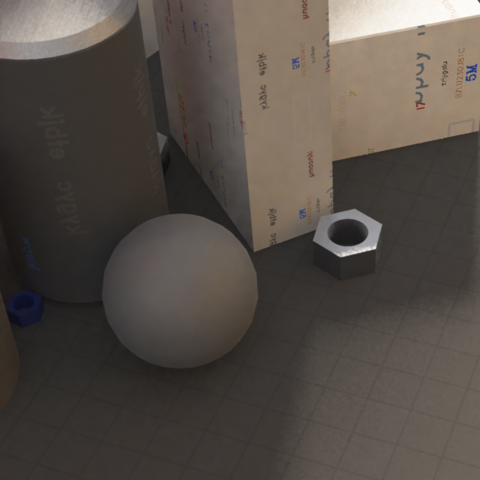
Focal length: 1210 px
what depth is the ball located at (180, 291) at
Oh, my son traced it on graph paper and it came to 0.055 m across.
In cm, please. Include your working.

Physical size = 5.5 cm, as given
Opposite edges: (102, 291), (257, 291)
Apparent size = 257 − 102 = 155 px
Distance = focal length × physical size ÷ apparent size = 1210 × 5.5 ÷ 155 = 42.9 cm
